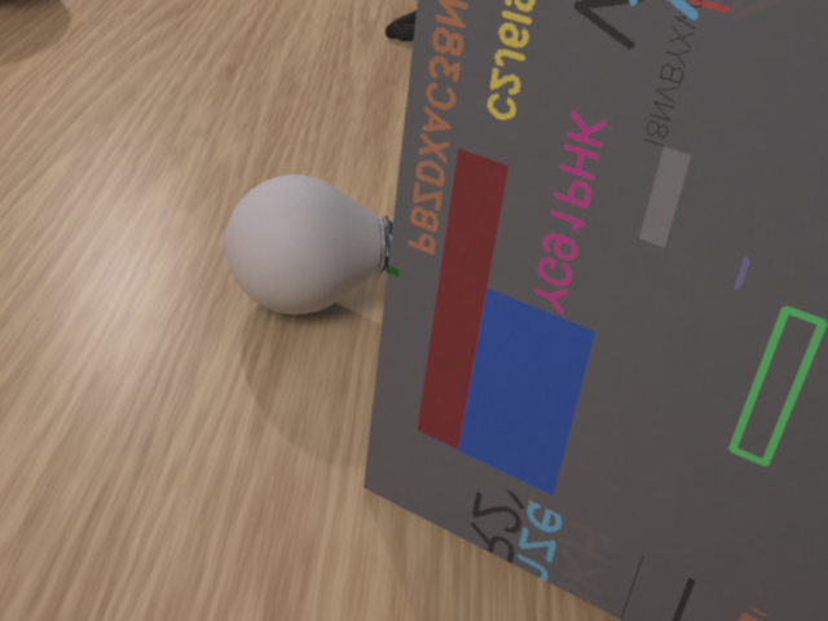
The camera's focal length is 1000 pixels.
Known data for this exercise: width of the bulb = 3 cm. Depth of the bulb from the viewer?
roughly 19.5 cm
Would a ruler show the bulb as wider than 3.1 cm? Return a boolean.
false
